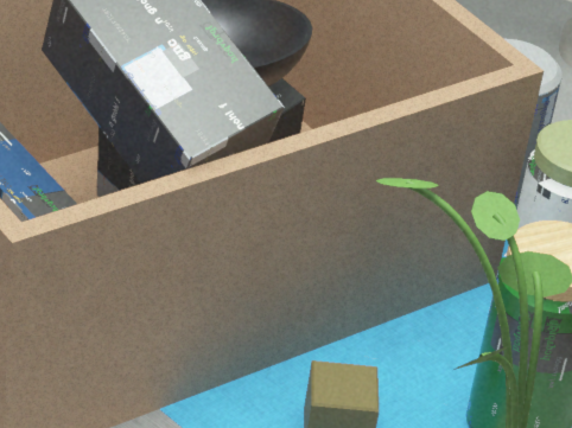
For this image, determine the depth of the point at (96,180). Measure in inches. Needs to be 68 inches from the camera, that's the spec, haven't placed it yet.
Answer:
Approx. 59.1 inches
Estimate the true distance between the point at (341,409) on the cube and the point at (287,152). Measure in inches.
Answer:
Approx. 6.2 inches
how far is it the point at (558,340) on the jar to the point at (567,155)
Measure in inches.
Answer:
Approx. 5.6 inches
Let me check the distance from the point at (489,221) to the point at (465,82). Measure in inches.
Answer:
Approx. 11.7 inches
